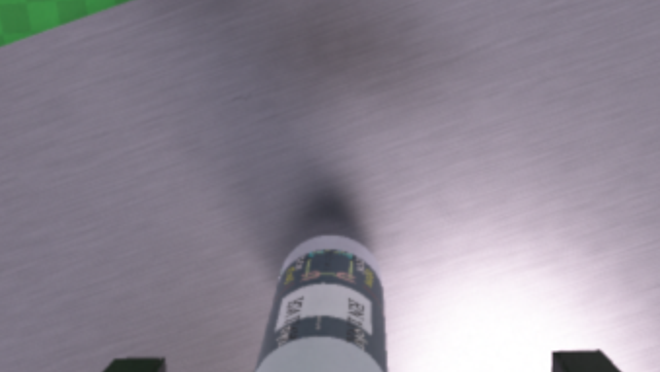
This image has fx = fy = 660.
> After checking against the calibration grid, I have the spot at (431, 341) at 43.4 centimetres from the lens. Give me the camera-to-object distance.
43.4 centimetres.
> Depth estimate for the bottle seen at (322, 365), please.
Approximately 28.8 centimetres.
